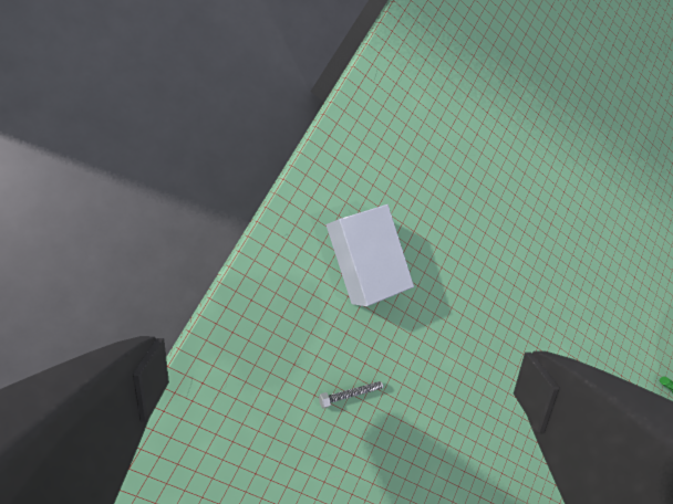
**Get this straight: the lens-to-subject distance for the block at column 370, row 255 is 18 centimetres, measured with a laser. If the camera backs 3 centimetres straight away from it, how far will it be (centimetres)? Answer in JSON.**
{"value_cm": 21}

